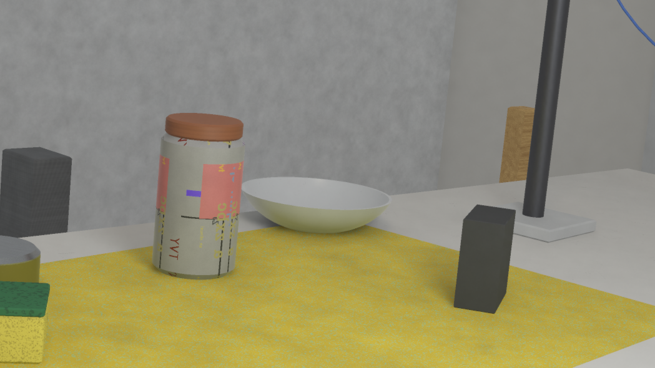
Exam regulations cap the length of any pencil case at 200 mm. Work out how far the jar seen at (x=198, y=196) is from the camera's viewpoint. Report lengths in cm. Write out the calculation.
Actual size: about 14.9 cm
Edge pixels: (192, 279), (205, 113)
Apparent size = sqrt((205 - 192)^2 + (279 - 113)^2) = 167 px
Focal length: about 1270 px
Distance = focal length * actual size / apparent size = 1270 * 14.9 / 167 = 113.3 cm
